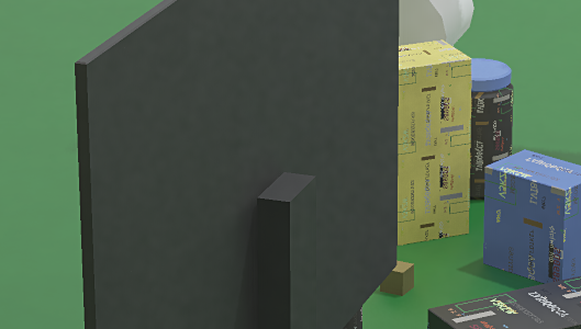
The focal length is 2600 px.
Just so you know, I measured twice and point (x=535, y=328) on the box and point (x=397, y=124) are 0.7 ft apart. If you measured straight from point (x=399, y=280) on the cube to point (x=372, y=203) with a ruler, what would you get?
0.8 ft

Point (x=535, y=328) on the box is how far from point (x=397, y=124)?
0.7 ft

